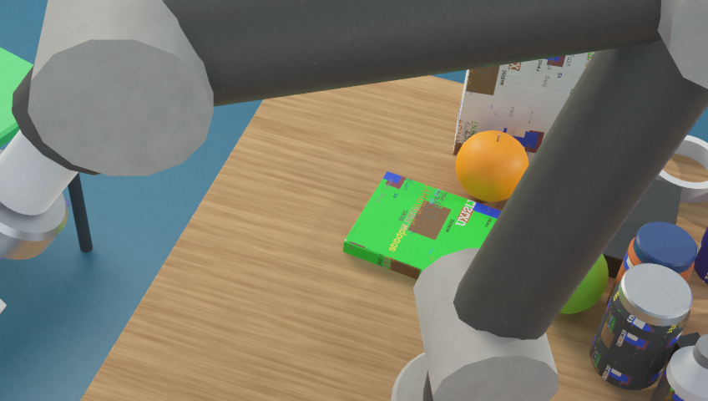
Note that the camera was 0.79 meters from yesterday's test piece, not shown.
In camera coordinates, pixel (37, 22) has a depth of 2.772 meters.
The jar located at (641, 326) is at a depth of 0.882 meters.
